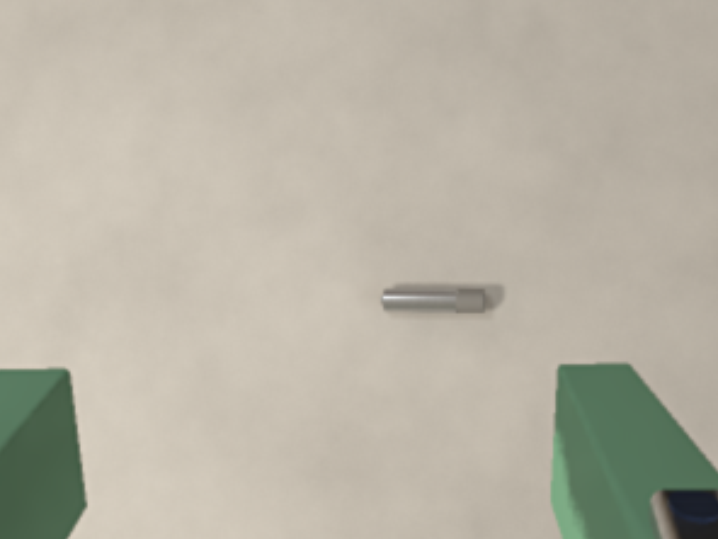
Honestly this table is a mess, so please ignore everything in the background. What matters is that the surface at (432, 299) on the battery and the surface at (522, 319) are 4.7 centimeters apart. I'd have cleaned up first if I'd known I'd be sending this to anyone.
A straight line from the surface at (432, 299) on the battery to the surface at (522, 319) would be 4.7 centimeters long.
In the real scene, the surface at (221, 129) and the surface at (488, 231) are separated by 15.5 centimeters, point to point.
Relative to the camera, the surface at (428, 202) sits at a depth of 44.8 centimeters.
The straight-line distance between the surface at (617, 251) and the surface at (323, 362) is 16 centimeters.
